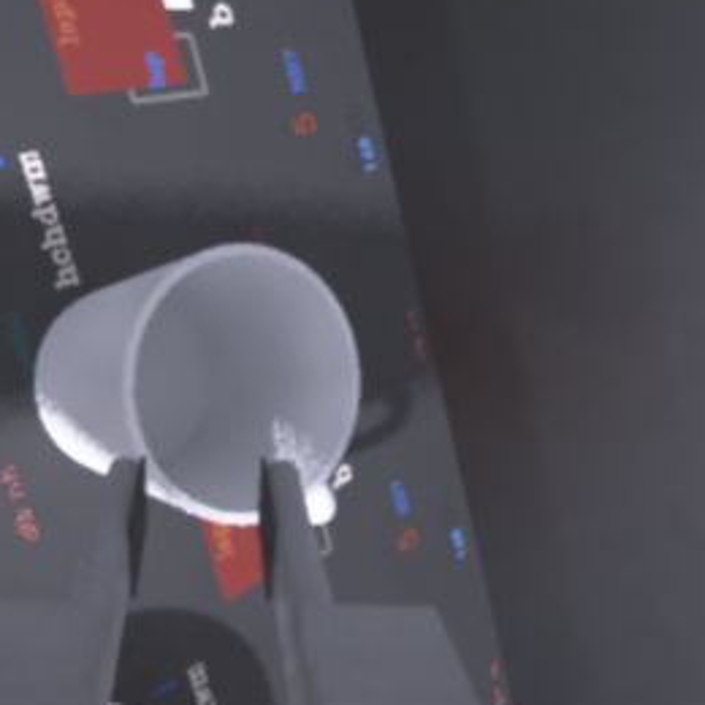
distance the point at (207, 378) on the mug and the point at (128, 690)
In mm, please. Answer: 151 millimetres
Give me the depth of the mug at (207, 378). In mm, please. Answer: 282 millimetres
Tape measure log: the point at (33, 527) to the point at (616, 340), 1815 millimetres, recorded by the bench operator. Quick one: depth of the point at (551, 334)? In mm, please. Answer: 1649 millimetres
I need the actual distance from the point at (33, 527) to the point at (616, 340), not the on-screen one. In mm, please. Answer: 1815 millimetres
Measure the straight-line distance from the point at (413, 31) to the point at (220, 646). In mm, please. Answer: 1335 millimetres
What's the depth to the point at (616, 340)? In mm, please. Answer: 1855 millimetres
